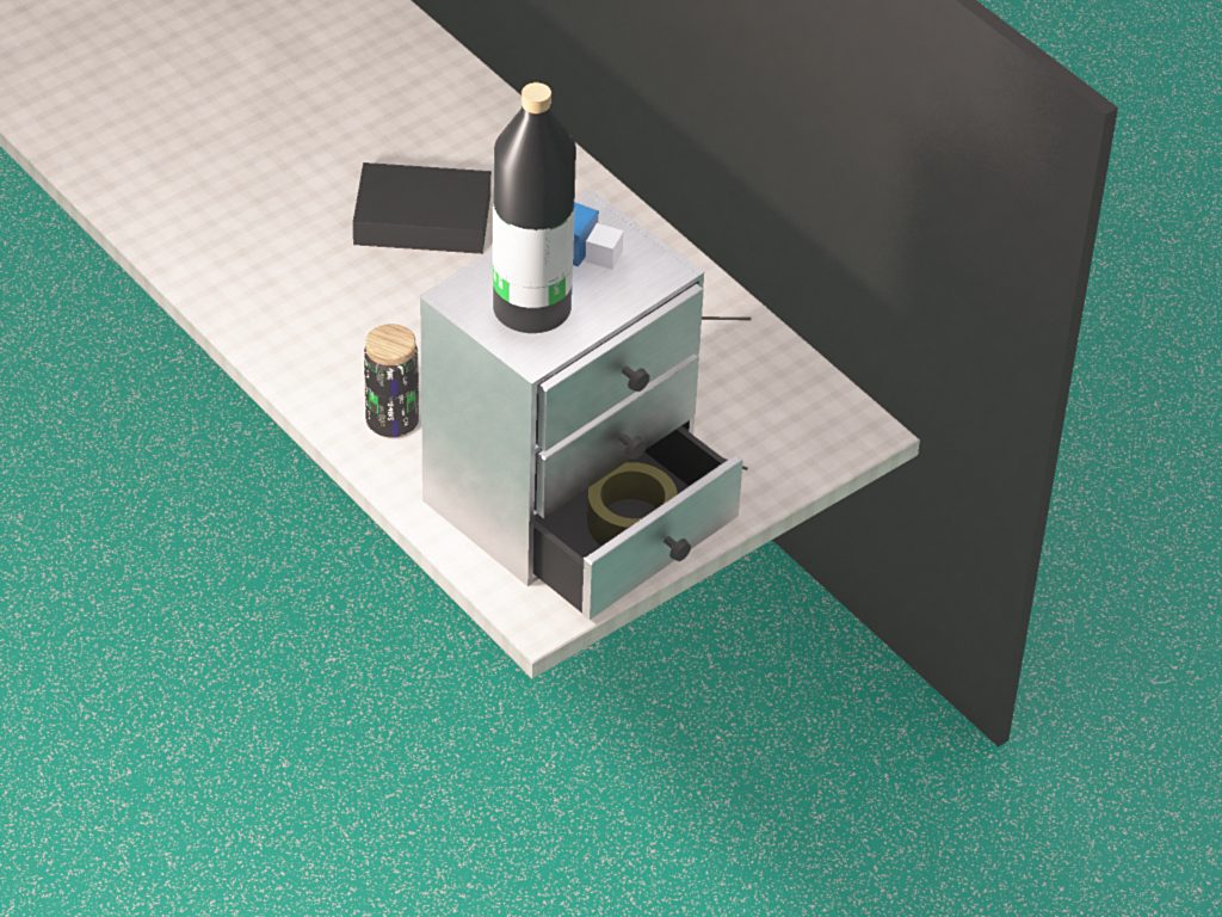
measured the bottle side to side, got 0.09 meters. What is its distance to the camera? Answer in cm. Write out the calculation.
True size ≈ 9.0 cm (your figure)
Edges: (494, 207), (574, 209)
Size in pixels = √((574 − 494)² + (209 − 207)²) = 80 px
Focal length ≈ 3610 px
Distance = focal length × true size / size in pixels = 3610 × 9.0 / 80 = 406.1 cm
